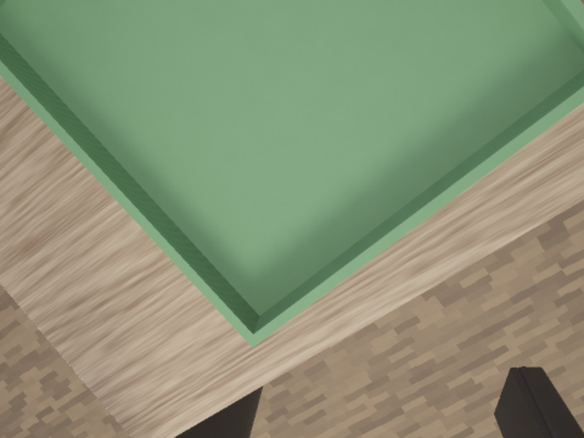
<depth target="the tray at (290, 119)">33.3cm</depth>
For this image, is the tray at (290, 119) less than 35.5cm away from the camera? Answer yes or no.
Yes
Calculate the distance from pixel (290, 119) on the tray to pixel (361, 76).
4.6cm
